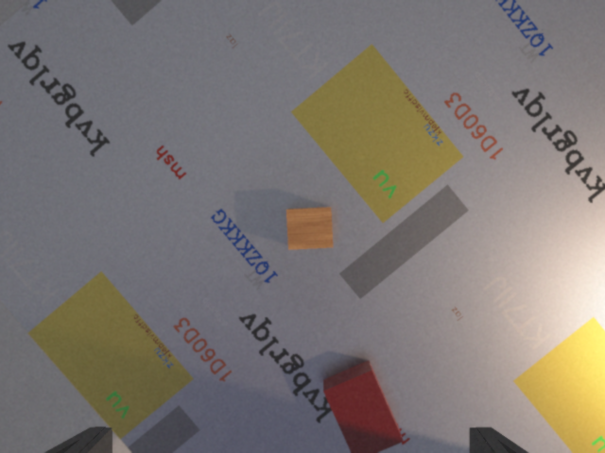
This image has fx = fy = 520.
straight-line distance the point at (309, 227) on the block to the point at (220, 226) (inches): 3
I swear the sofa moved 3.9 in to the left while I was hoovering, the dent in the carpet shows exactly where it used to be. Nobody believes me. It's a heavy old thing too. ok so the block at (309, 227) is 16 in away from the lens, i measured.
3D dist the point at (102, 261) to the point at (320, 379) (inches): 8
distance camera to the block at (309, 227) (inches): 16
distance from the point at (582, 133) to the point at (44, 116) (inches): 18
